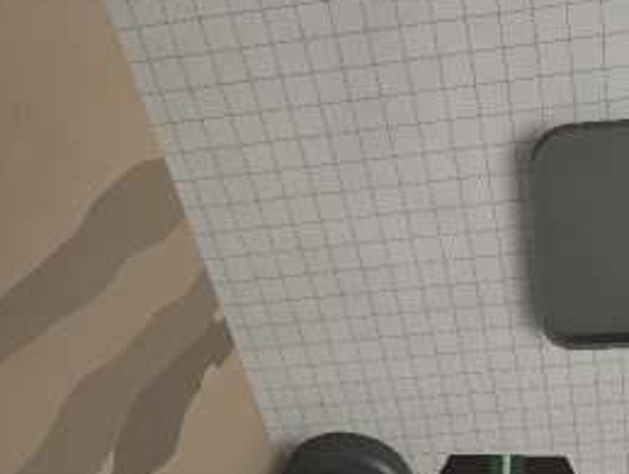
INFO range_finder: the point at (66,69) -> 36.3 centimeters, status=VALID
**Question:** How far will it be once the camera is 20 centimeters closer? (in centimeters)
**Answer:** 16.3

